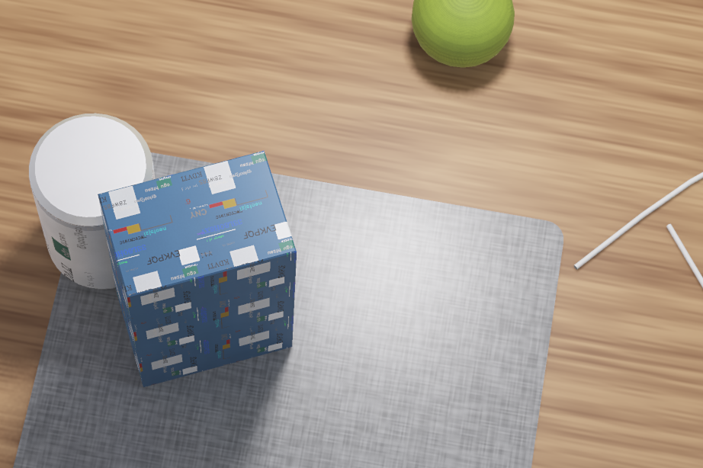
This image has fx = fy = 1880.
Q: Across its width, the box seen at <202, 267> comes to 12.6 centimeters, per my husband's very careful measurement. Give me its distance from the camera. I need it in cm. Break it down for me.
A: Physical size = 12.6 cm, as given
Opposite edges: (117, 291), (293, 243)
Size in pixels = √((293 − 117)² + (291 − 243)²) = 182 px
Depth = focal length × physical size ÷ size in pixels = 1880 × 12.6 ÷ 182 = 130.2 cm
